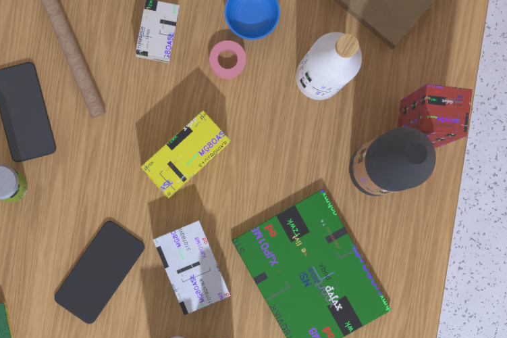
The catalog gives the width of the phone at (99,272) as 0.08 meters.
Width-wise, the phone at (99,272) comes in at 0.08 meters.
